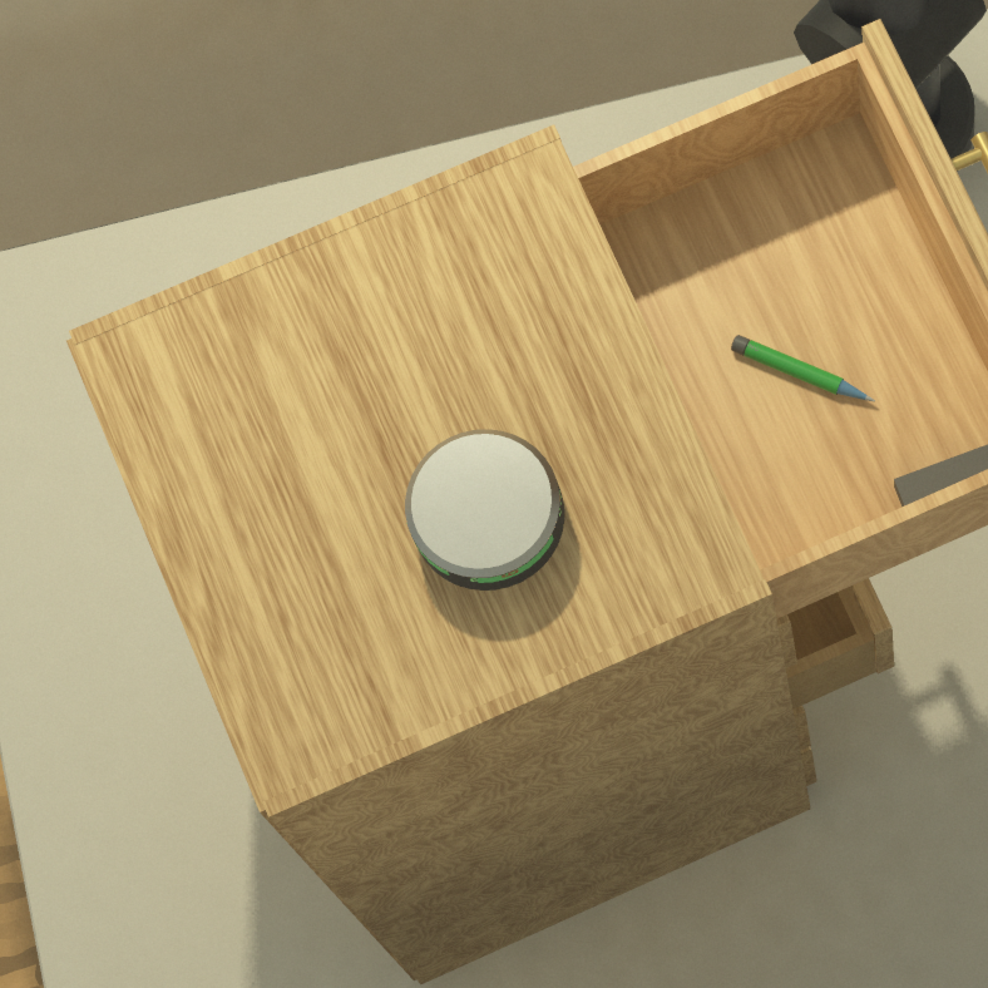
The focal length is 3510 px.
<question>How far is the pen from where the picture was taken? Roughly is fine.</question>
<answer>208 cm</answer>
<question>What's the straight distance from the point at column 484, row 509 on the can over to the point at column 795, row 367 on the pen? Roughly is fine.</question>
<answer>25 cm</answer>
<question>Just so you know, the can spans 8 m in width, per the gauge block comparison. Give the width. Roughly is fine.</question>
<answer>I think there's been a mix-up: it looks like 8 cm, not 8 m.</answer>
